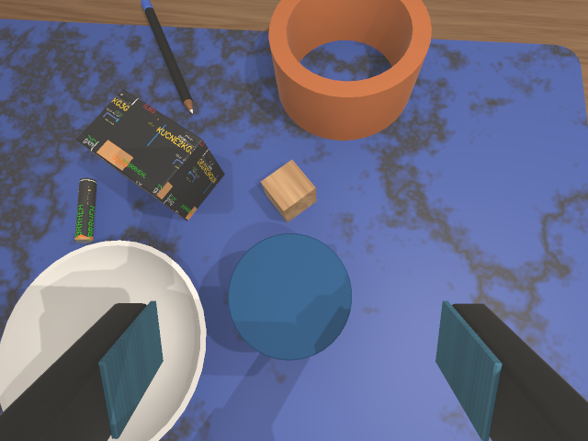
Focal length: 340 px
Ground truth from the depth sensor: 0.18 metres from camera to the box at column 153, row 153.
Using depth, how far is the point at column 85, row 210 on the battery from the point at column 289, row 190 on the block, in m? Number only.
0.129

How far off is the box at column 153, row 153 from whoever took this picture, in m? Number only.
0.18

